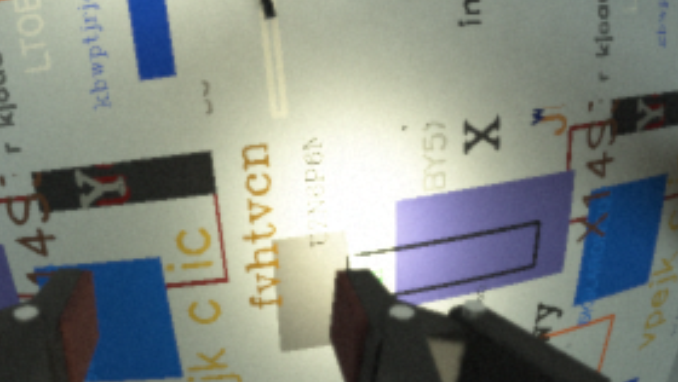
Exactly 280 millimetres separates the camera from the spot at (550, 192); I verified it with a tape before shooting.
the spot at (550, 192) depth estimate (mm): 280
